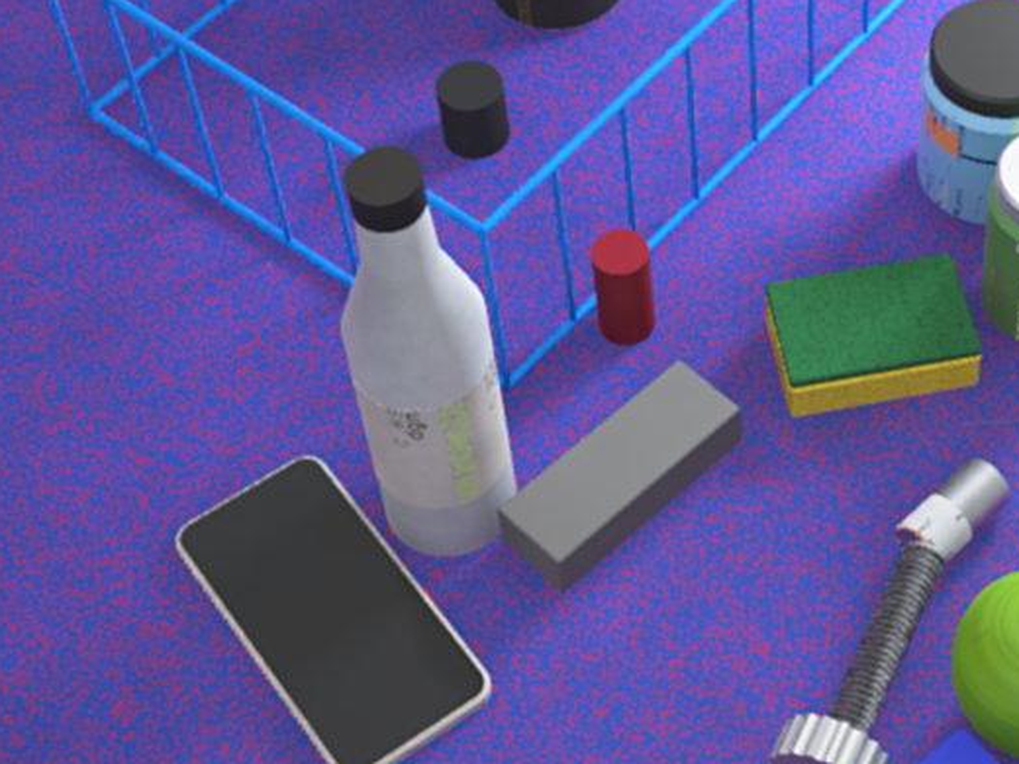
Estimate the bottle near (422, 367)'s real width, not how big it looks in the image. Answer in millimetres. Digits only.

57

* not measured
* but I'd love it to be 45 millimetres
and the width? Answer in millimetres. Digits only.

57

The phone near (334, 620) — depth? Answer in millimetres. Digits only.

1078

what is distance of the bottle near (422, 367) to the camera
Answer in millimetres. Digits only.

1000

